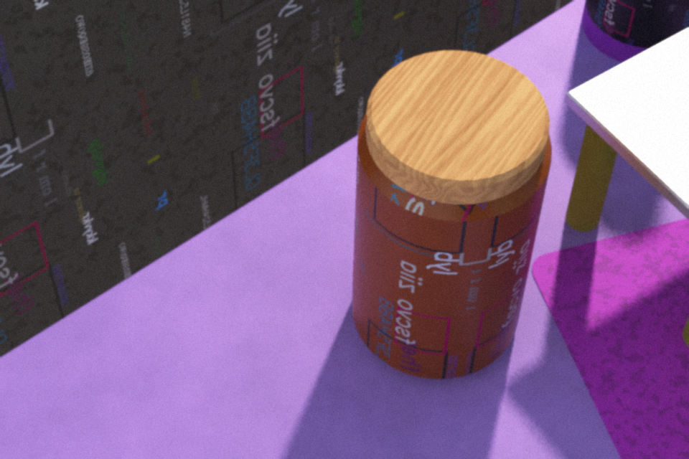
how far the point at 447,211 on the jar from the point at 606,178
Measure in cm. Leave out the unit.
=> 15.6
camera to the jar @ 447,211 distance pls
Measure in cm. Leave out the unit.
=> 56.5
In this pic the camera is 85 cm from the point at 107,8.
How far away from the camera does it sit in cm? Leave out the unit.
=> 85
